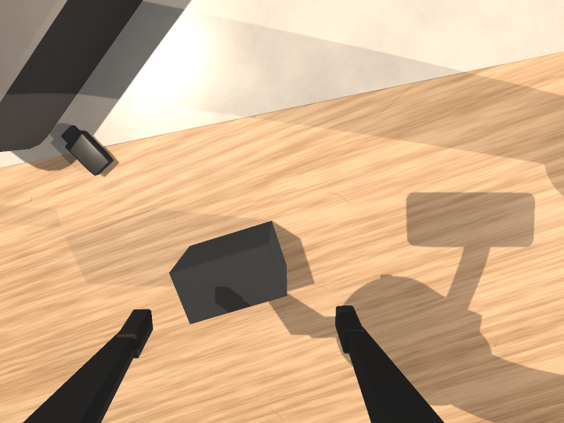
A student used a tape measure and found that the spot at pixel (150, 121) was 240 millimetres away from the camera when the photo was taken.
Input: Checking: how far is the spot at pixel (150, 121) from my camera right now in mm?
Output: That's 240 millimetres.
